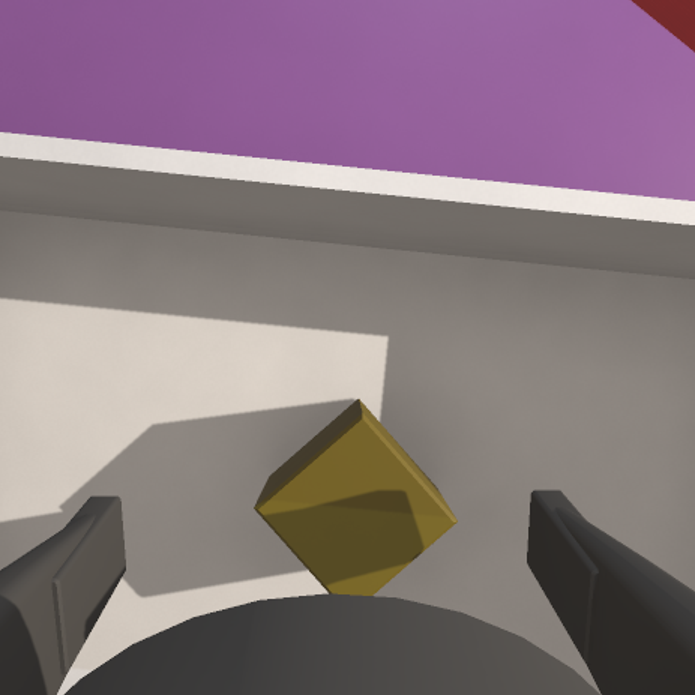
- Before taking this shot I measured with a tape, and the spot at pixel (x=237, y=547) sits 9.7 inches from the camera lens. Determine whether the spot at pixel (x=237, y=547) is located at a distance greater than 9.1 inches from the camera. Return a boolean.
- true
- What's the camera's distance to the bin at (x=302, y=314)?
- 9.6 inches
